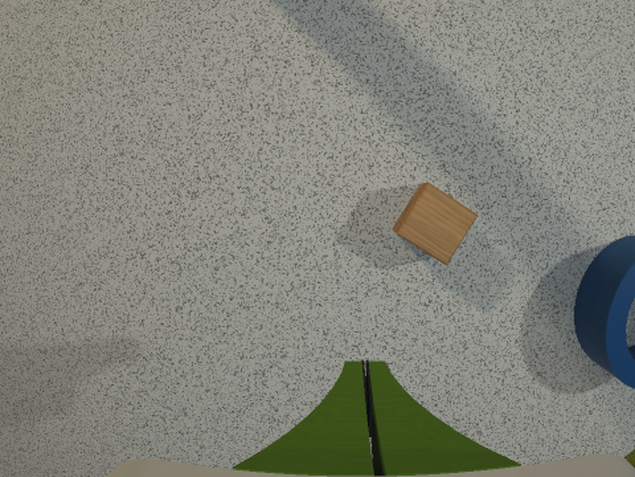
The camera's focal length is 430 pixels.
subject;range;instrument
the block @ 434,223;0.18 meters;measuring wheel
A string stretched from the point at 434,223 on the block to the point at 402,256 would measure 0.034 meters.
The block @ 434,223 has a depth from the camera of 0.18 meters.
